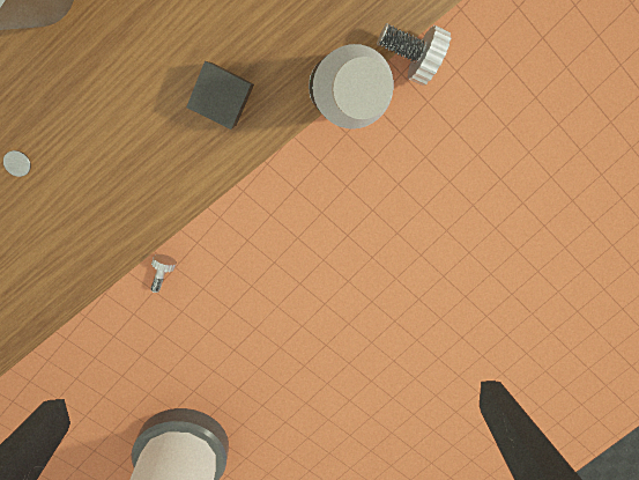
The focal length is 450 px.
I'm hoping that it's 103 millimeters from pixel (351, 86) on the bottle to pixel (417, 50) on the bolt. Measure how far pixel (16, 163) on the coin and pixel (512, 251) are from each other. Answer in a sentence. It comes to 411 millimeters.
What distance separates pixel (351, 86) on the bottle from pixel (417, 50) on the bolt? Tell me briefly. Around 113 millimeters.
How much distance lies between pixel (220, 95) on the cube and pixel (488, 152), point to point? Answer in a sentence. I get 214 millimeters.
